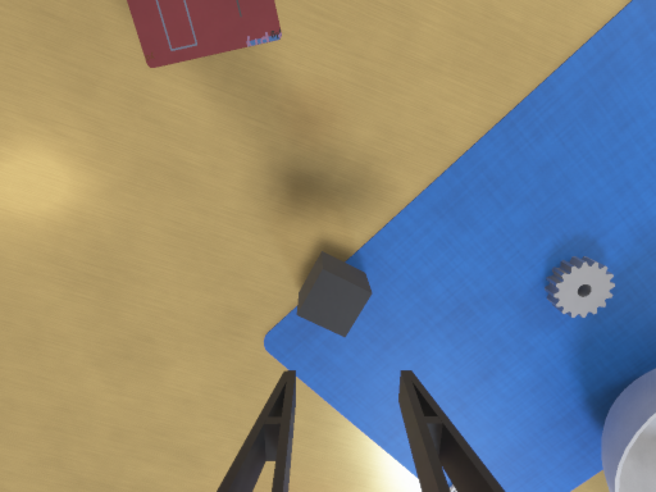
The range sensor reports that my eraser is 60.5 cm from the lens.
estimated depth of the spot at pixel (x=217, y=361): 31.8 cm.
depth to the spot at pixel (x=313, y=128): 26.7 cm.
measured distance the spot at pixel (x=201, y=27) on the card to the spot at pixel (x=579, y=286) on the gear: 30.8 cm.
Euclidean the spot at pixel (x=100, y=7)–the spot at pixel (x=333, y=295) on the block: 22.5 cm.
